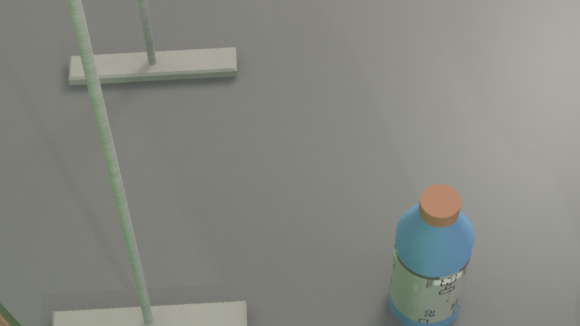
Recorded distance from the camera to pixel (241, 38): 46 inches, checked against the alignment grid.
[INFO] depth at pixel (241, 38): 46 inches.
